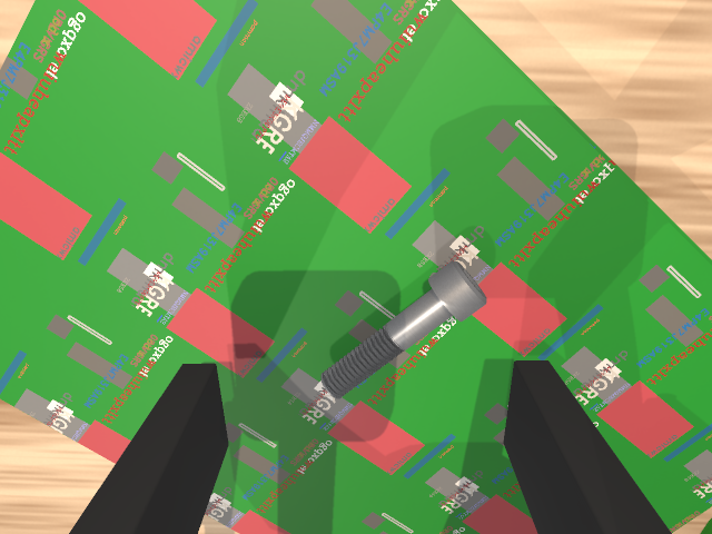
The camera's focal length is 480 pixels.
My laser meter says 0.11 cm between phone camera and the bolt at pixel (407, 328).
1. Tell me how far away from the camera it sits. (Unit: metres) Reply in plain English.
It looks closer to 0.109 m, so I'd double-check that 0.11 cm.
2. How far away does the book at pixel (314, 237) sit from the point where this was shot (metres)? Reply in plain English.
I'd estimate 0.111 m.
